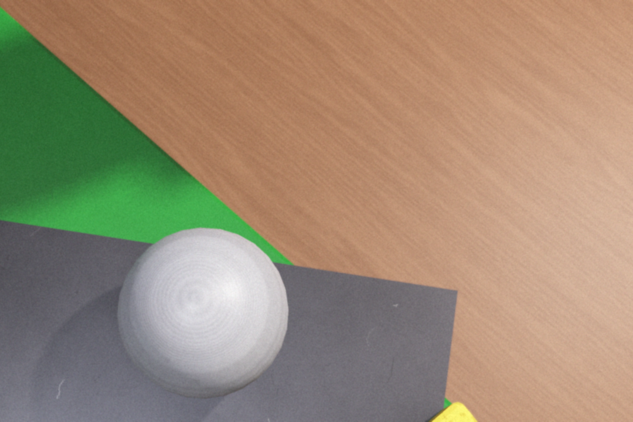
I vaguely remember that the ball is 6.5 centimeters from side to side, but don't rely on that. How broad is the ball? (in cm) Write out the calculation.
Depth ≈ 40.6 cm
Edges: (131, 269), (275, 356)
Span in the image = √((275 - 131)² + (356 - 269)²) = 168 px
Focal length ≈ 1070 px
Real span = depth × span in the image / focal length = 40.6 × 168 / 1070 = 6.4 cm
